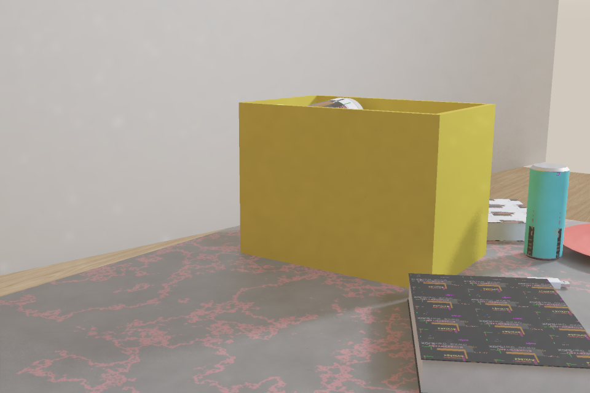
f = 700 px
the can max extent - 14 centimeters.
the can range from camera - 98 centimeters.
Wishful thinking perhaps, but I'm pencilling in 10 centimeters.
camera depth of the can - 98 centimeters.
